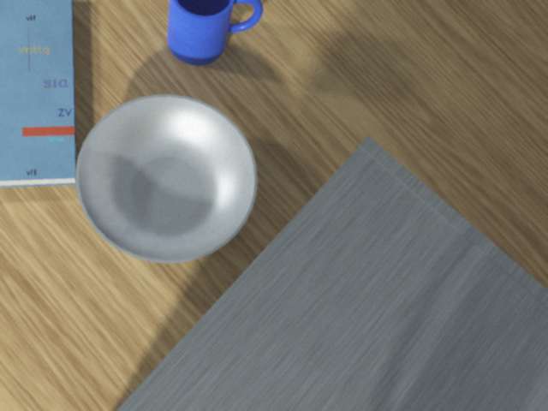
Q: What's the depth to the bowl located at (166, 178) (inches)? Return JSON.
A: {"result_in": 32.2}
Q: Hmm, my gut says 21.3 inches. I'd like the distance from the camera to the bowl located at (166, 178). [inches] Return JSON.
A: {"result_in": 32.2}
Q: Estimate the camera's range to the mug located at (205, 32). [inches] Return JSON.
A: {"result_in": 31.6}
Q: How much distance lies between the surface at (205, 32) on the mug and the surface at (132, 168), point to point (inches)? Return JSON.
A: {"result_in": 6.5}
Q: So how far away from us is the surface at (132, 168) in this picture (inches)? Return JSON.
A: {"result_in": 32.1}
